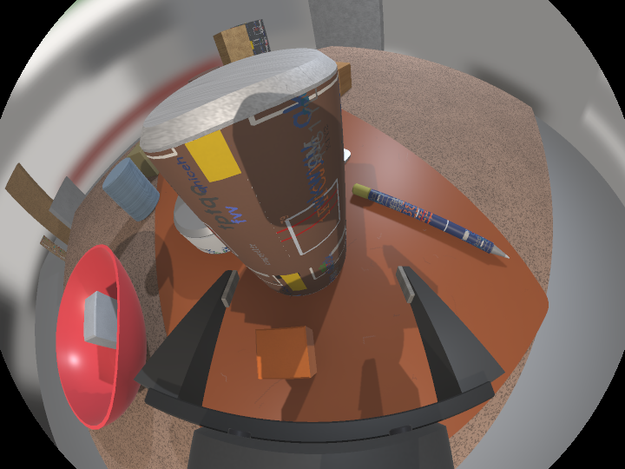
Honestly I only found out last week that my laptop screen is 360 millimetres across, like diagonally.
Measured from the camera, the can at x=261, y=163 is 43 millimetres away.
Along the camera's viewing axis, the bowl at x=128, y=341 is 79 millimetres out.
